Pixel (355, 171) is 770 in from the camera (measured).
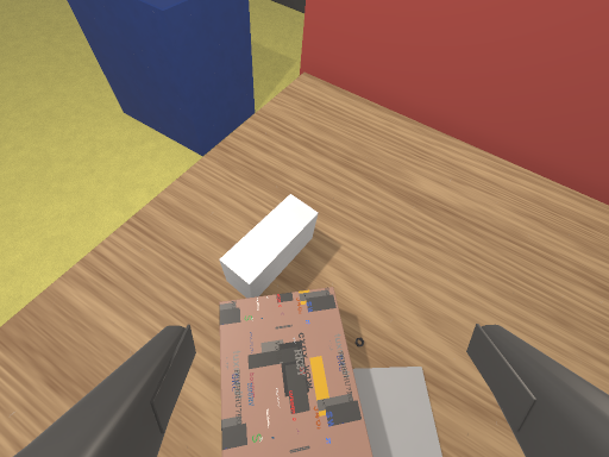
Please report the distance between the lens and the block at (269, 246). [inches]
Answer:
13.2 in
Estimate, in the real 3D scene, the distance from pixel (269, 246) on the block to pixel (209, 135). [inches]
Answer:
52.3 in
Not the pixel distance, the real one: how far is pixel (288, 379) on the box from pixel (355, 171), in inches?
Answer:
13.9 in
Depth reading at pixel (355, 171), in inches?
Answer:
770 in can't be right. It looks like about 19.8 in.
